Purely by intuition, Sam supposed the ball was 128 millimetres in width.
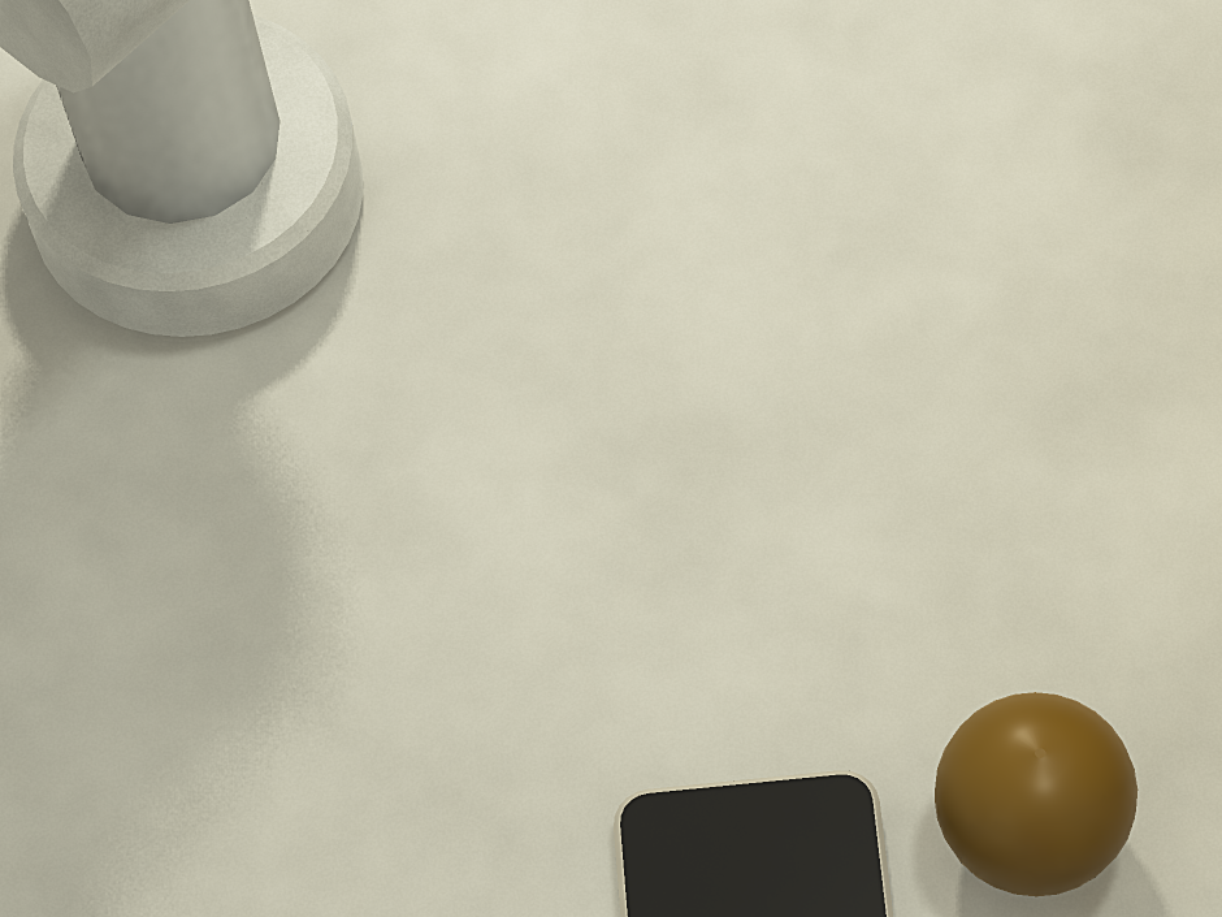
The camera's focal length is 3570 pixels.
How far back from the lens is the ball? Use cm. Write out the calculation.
Physical size ≈ 5.6 cm
Endpoints: (935, 794), (1136, 794)
Apparent size = 1136 - 935 = 201 px
Depth = focal length · physical size / apparent size = 3570 · 5.6 / 201 = 99.5 cm
